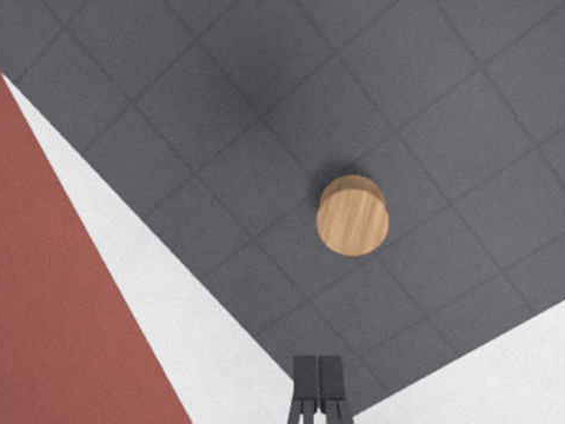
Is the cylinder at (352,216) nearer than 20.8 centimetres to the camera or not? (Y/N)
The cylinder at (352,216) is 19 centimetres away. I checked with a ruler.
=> Y.
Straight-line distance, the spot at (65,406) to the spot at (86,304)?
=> 36.6 centimetres.
